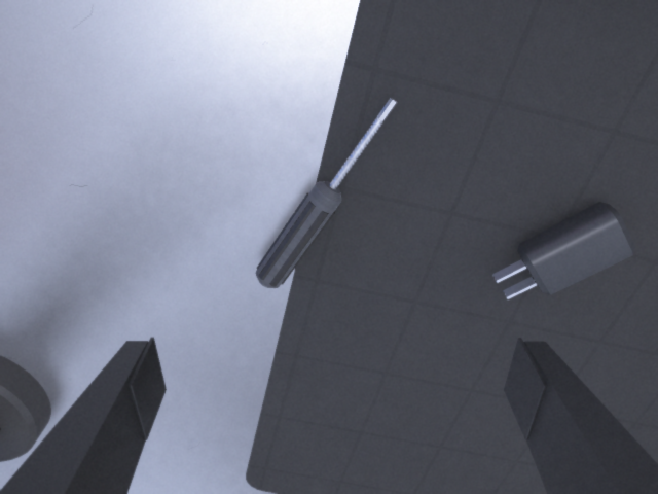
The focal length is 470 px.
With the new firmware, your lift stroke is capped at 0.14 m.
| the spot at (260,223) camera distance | 0.24 m |
